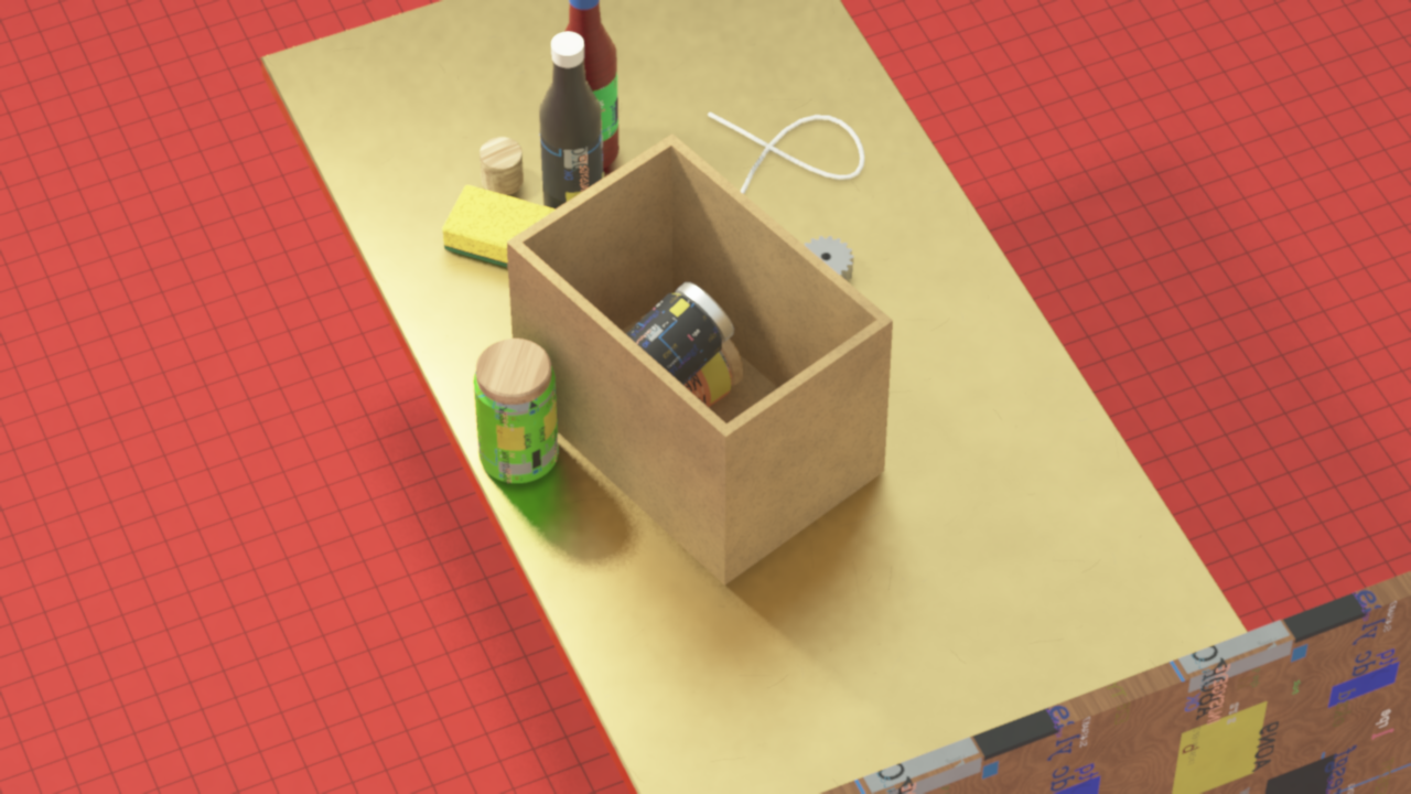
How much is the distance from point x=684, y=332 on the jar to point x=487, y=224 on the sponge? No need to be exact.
roughly 0.3m
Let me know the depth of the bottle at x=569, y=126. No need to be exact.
roughly 3.8m
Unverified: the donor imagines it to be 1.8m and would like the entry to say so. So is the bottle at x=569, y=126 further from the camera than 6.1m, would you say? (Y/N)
N
